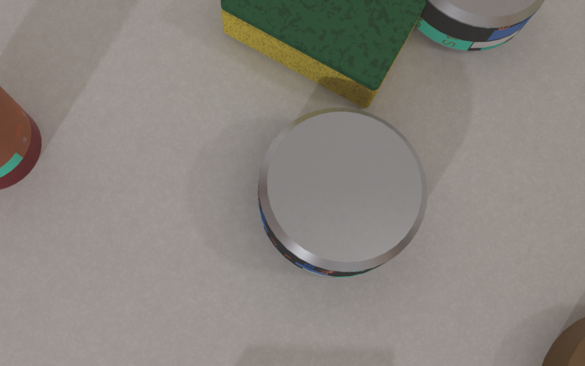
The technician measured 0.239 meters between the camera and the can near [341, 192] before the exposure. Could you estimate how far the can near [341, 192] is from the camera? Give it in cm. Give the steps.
Depth: about 23.9 cm (from the question)
Answer: 23.9 cm
